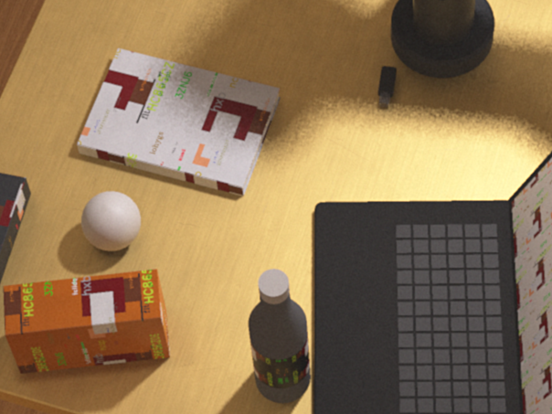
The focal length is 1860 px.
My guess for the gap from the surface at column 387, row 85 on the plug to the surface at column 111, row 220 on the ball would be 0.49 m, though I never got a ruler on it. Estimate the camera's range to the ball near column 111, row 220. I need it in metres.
2.04
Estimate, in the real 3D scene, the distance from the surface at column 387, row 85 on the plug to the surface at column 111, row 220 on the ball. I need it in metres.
0.37
